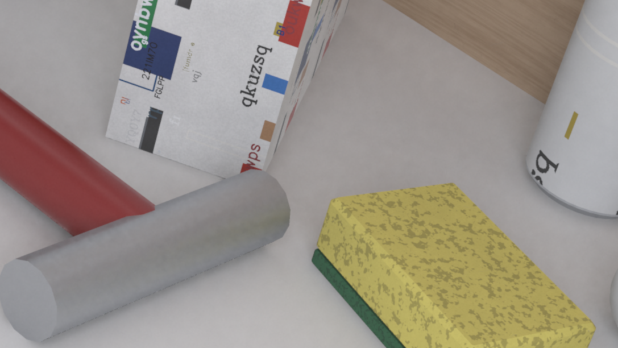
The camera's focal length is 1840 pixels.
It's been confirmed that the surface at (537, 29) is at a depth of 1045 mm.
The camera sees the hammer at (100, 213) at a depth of 797 mm.
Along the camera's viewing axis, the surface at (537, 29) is 1045 mm out.
